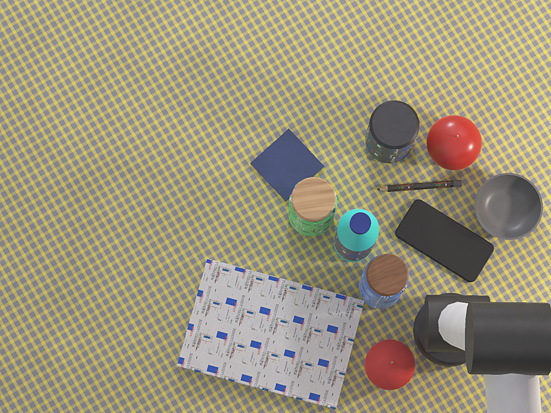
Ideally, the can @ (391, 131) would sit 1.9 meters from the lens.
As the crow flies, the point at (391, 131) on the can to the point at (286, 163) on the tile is 0.19 meters.
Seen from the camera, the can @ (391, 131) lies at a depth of 2.36 meters.
